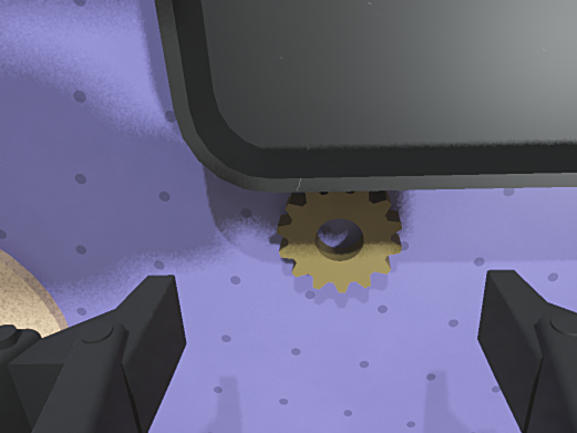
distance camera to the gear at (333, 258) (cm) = 14
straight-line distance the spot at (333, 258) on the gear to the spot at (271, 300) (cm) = 3
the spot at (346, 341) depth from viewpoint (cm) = 16.2
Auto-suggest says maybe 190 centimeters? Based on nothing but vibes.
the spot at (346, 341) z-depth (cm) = 16.2
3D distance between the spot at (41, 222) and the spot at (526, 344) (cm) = 14.2
